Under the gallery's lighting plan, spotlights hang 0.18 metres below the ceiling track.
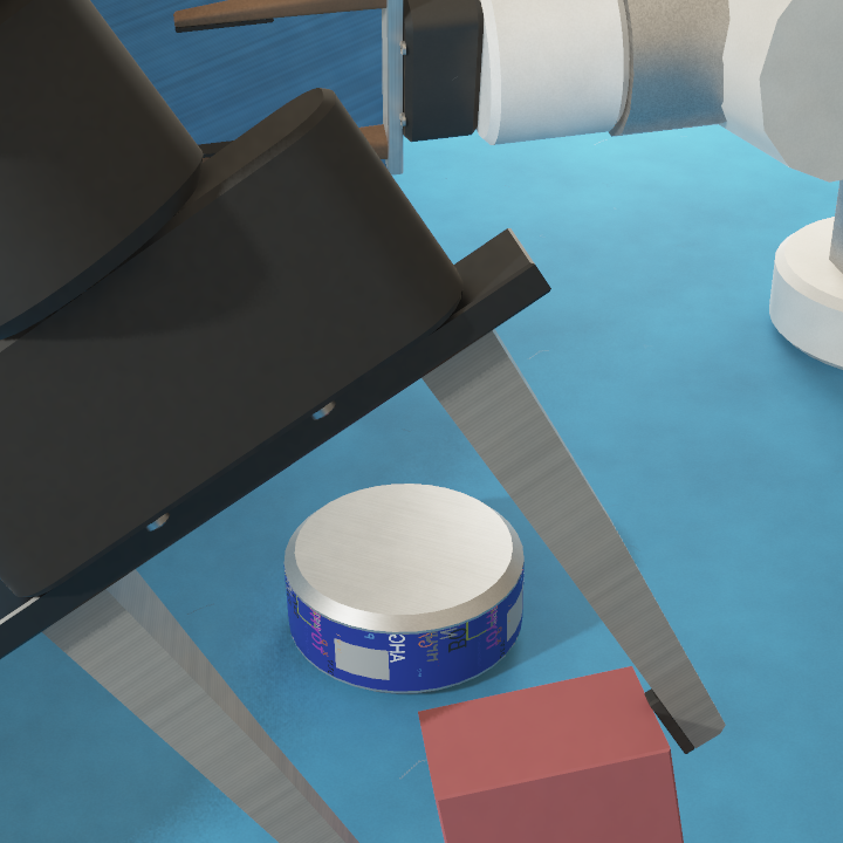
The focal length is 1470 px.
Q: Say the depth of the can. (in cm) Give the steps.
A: Actual size ≈ 8.2 cm
Endpoints: (286, 588), (522, 588)
Size in pixels = 522 - 286 = 236 px
Depth = focal length × actual size / size in pixels = 1470 × 8.2 / 236 = 51.1 cm
